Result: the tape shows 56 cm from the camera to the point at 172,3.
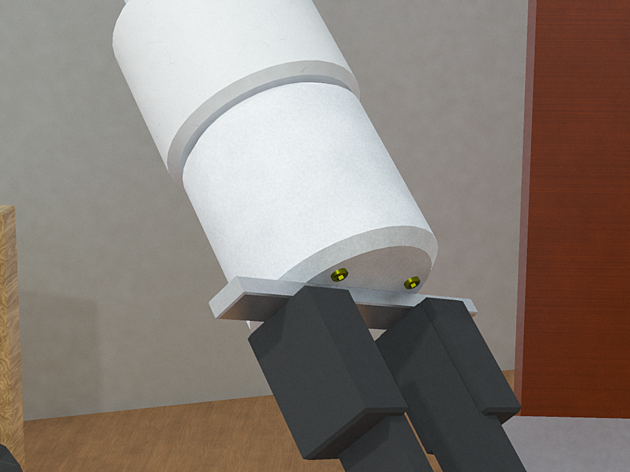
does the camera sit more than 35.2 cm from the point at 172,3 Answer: yep
